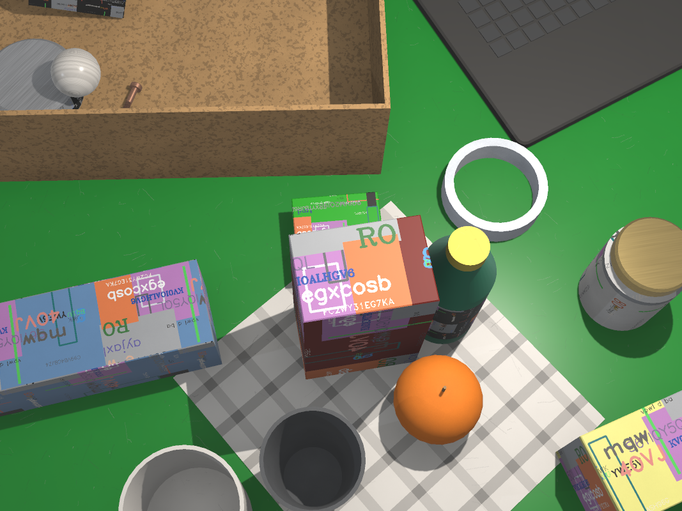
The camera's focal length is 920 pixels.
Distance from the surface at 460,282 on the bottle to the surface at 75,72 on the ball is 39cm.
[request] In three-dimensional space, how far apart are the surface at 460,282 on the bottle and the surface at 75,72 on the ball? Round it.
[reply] 39cm
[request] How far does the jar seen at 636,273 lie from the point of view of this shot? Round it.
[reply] 73cm
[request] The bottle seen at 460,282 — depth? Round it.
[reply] 69cm
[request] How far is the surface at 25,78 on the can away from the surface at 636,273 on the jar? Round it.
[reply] 57cm
